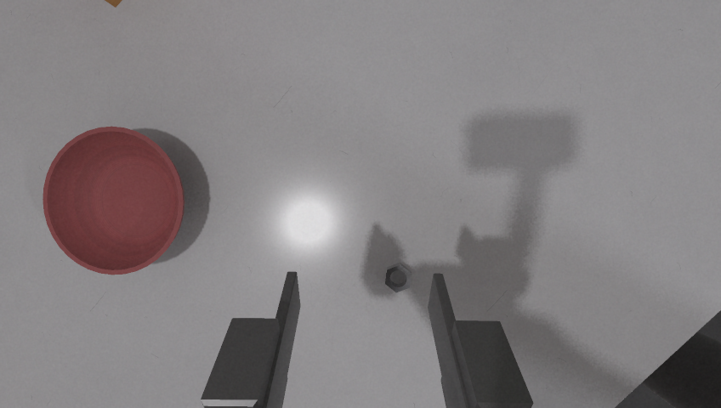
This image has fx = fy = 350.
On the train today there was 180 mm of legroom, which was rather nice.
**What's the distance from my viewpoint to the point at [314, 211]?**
238 mm or so.

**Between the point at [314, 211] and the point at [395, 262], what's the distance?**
They're about 65 mm apart.

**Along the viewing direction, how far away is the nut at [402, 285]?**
Looks like 228 mm.

